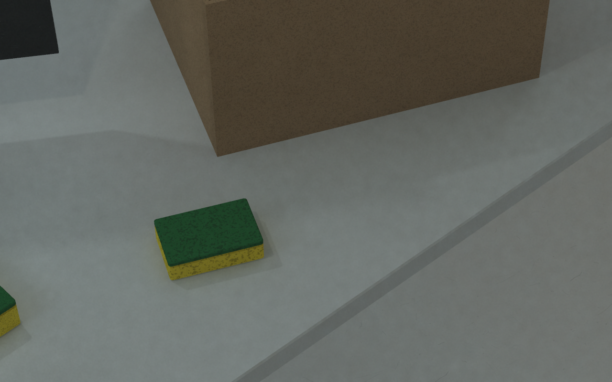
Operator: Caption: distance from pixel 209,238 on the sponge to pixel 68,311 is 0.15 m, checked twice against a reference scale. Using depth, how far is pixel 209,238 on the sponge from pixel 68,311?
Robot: It's 0.15 m, as stated.
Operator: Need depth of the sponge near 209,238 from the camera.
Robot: 1.42 m.
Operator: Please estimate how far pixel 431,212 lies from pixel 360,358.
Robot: Straight line: 0.74 m.
